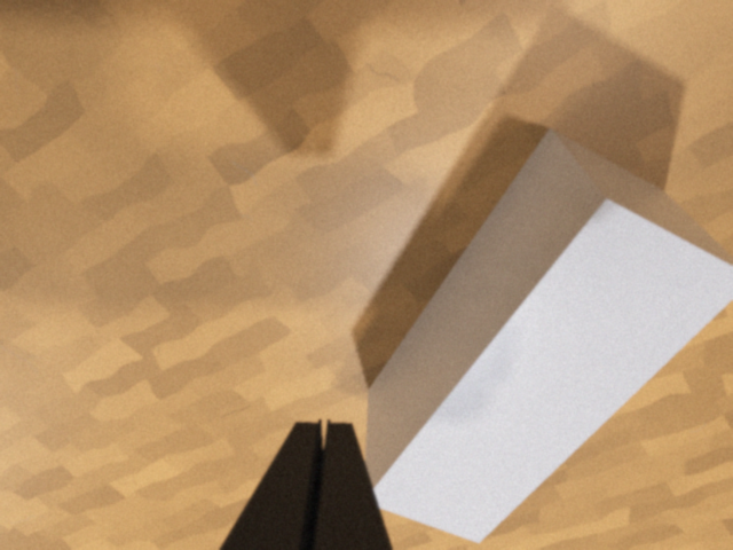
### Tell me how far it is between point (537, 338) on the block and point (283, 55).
9.4 centimeters

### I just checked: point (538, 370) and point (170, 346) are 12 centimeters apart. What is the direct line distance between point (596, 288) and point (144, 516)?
20.8 centimeters

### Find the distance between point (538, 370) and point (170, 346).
12 centimeters

